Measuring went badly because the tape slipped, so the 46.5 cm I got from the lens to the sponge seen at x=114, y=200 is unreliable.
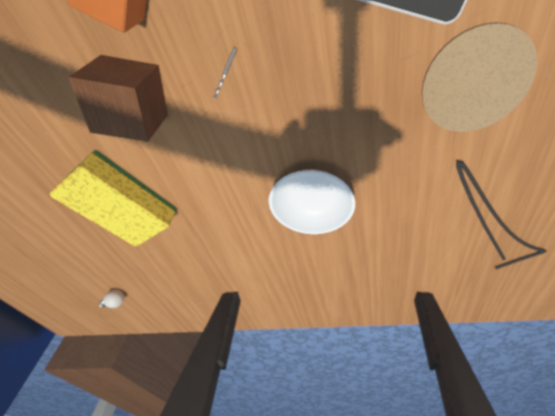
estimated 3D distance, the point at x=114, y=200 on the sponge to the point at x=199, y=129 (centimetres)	12.7
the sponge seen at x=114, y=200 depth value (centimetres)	37.8
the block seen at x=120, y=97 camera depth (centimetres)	27.3
